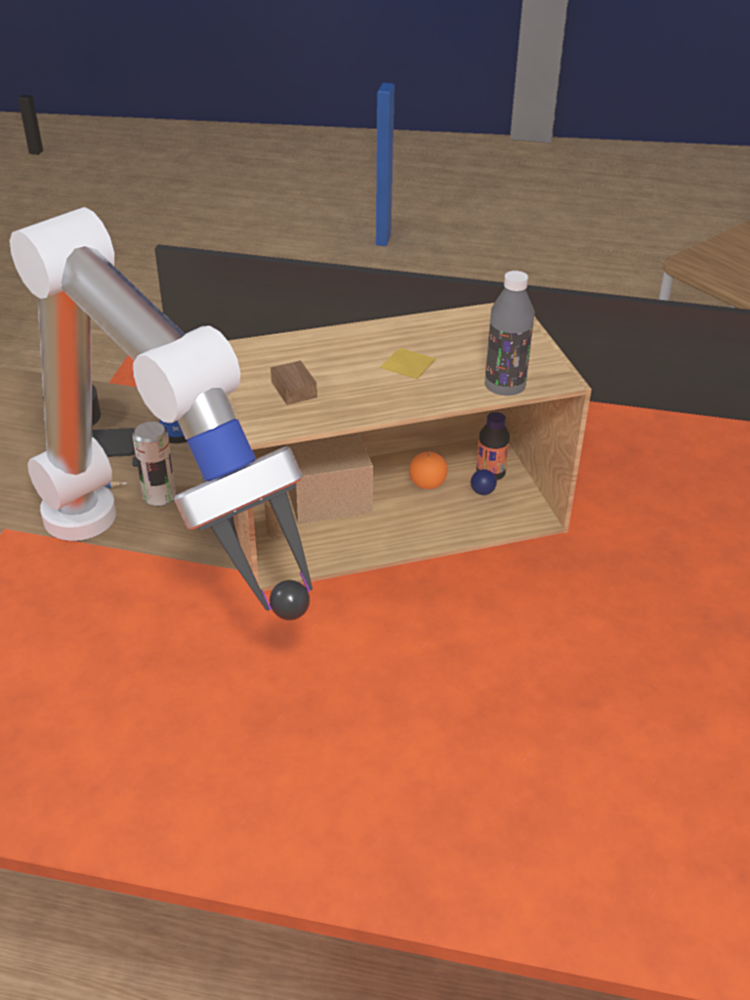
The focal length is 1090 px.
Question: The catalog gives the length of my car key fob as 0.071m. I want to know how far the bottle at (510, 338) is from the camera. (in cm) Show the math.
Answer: Physical size ≈ 17.5 cm
Opposite edges: (503, 395), (517, 272)
Apparent size = √((517 − 503)² + (395 − 272)²) = 124 px
Distance = focal length × physical size ÷ apparent size = 1090 × 17.5 ÷ 124 = 153.8 cm
